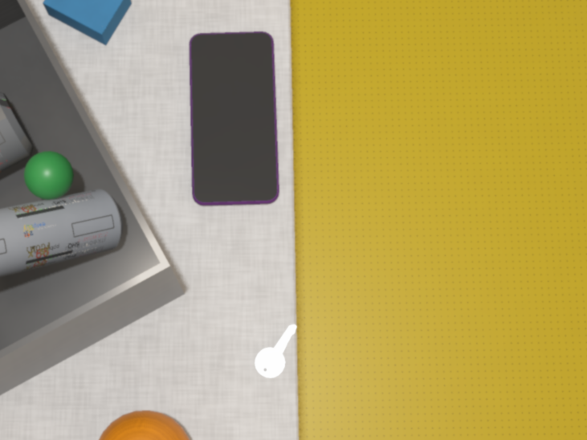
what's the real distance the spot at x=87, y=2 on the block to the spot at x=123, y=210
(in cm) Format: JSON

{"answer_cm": 18.9}

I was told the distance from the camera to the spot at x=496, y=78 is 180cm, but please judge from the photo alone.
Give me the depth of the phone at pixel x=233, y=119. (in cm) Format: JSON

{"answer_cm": 87.5}

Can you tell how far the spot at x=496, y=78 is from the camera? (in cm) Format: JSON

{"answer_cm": 176.8}

